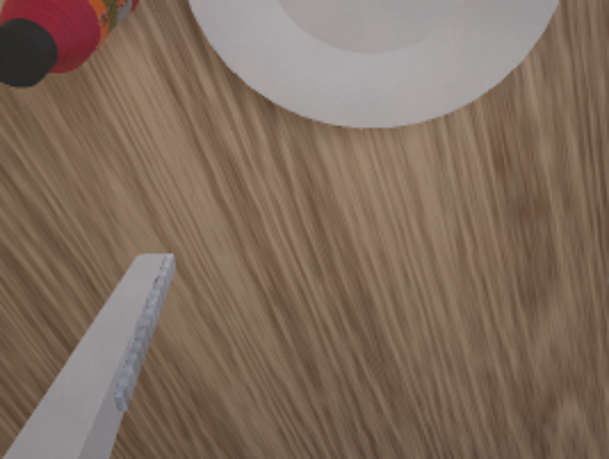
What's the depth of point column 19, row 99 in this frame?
42.1 centimeters
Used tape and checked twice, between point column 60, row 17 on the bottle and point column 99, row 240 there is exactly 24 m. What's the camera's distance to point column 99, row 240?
49.9 centimeters
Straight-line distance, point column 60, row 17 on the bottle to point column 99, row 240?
That 24 m doesn't fit this picture. I'd estimate 24.1 centimeters.
